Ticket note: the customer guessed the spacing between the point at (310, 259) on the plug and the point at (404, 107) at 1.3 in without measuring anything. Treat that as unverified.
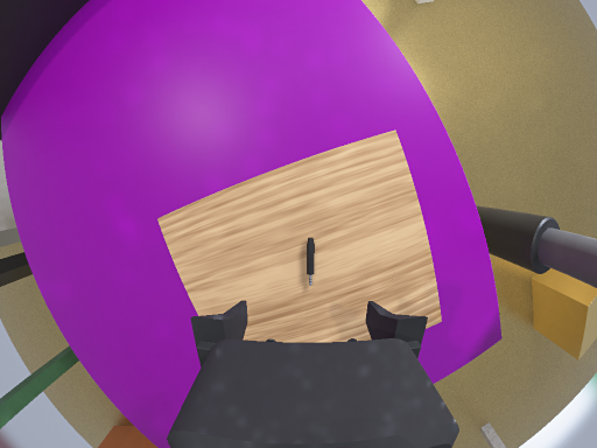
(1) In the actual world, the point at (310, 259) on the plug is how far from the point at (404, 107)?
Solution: 8.1 in.
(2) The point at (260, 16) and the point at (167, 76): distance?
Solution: 5.6 in.
